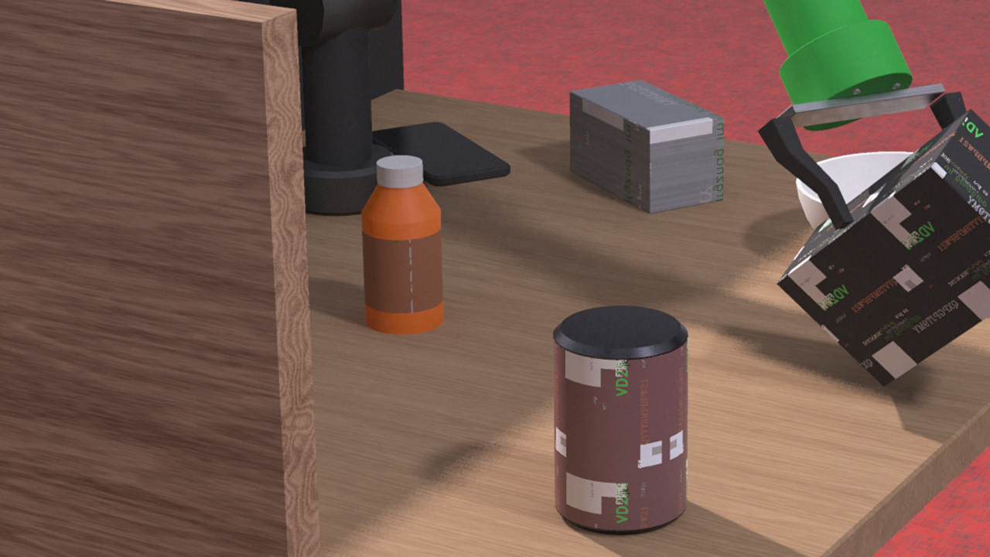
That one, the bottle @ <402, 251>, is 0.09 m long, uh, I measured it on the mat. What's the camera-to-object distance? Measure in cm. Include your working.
Actual size = 9.0 cm (from the question)
Edges: (399, 155), (404, 333)
Size in the image = √((404 − 399)² + (333 − 155)²) = 178 px
Focal length ≈ 2650 px
Depth = focal length × actual size / size in the image = 2650 × 9.0 / 178 = 134.0 cm
